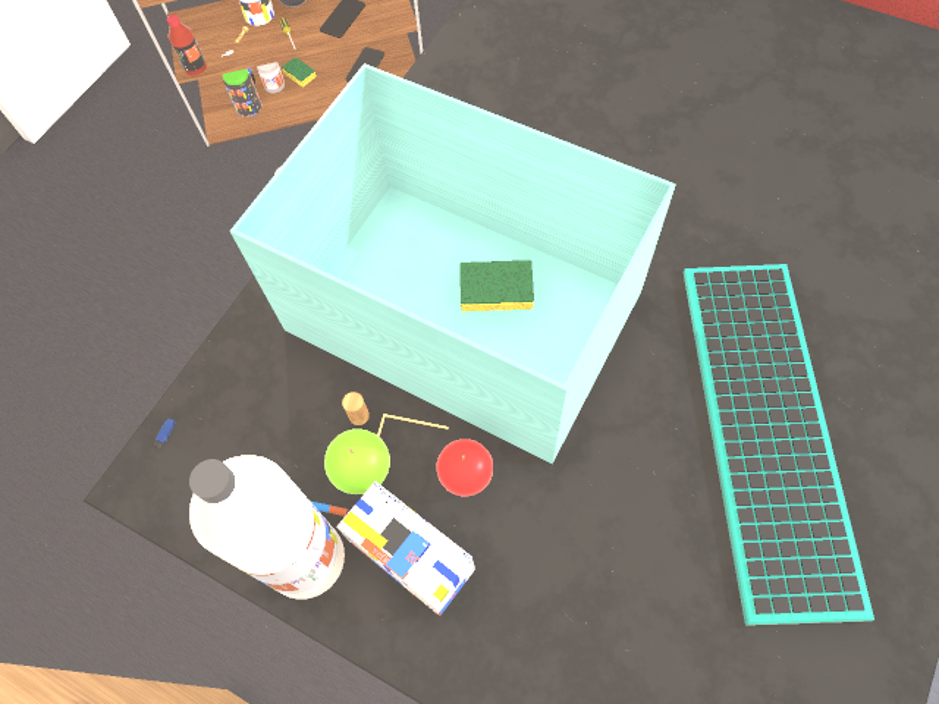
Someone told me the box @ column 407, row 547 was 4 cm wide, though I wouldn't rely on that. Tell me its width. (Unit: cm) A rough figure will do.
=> 6 cm
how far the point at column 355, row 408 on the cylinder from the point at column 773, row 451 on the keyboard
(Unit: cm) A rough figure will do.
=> 48 cm
